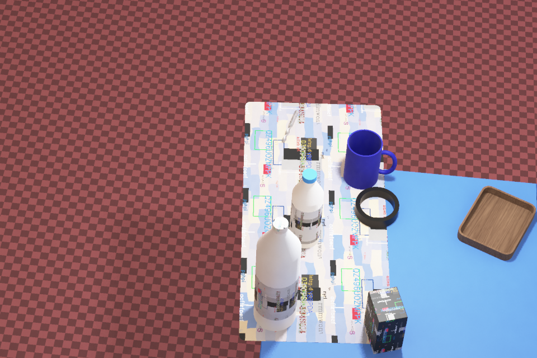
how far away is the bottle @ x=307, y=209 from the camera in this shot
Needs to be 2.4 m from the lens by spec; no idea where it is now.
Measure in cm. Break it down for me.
Physical span ≈ 6.6 cm
Edge pixels: (290, 207), (322, 209)
Apparent span = sqrt((322 - 290)^2 + (209 - 207)^2) = 32 px
Focal length ≈ 1450 px
Depth = focal length * physical span / apparent span = 1450 * 6.6 / 32 = 299.1 cm
